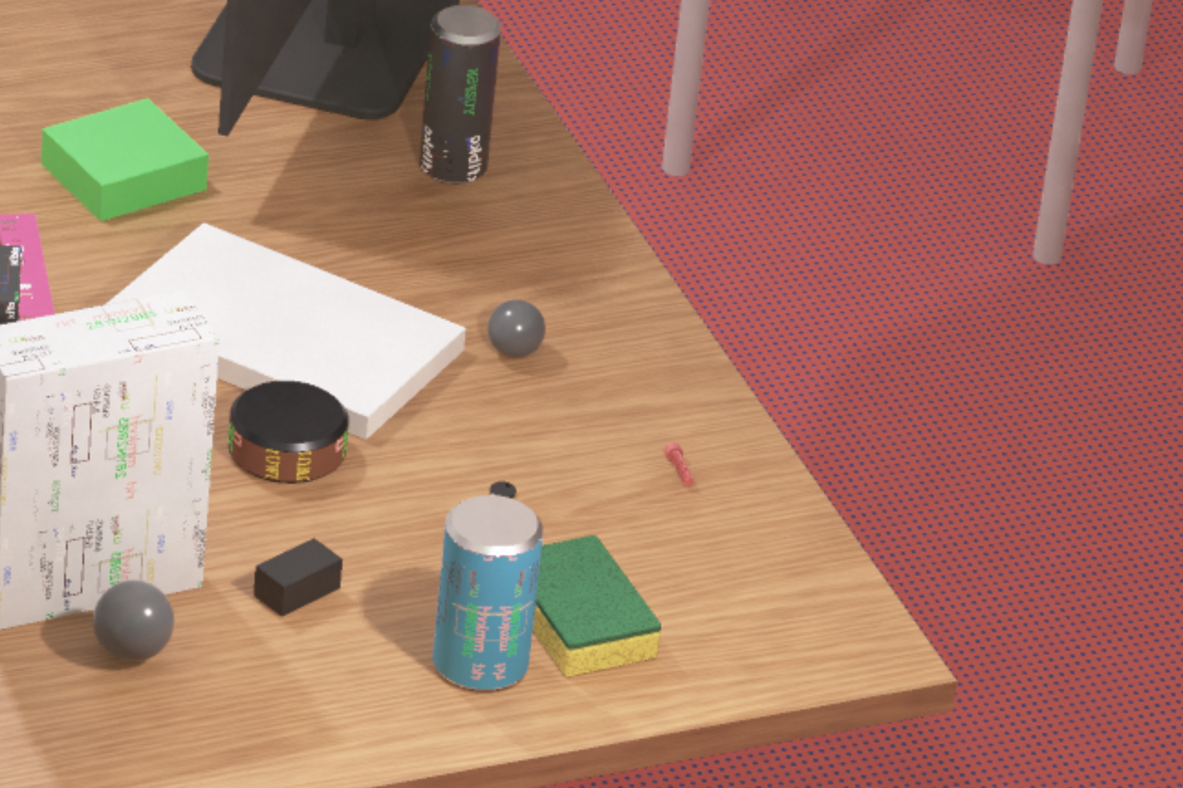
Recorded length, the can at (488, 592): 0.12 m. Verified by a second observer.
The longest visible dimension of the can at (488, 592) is 0.12 m.
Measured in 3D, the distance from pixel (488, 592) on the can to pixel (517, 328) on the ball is 0.35 m.
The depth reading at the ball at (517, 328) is 3.87 m.
